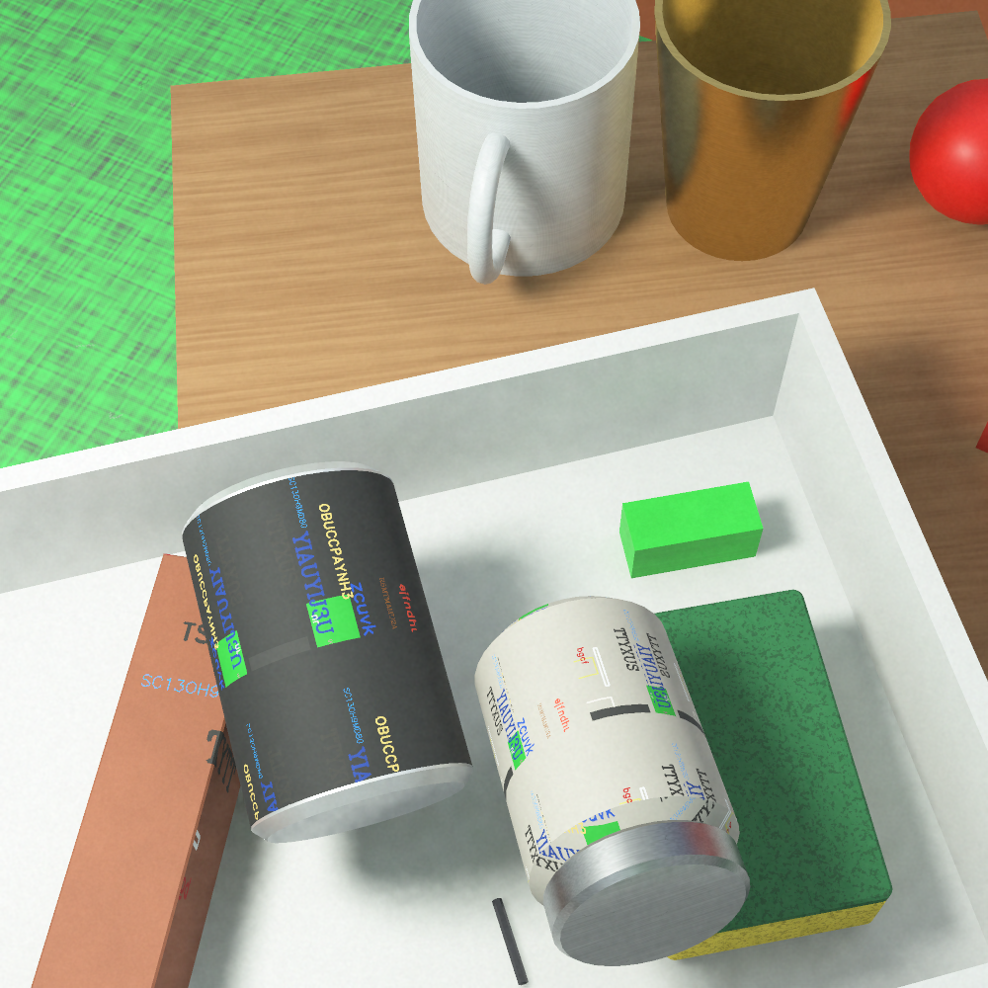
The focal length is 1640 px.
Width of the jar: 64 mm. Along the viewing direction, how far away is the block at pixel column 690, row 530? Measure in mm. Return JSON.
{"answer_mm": 618}

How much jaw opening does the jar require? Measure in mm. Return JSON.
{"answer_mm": 64}

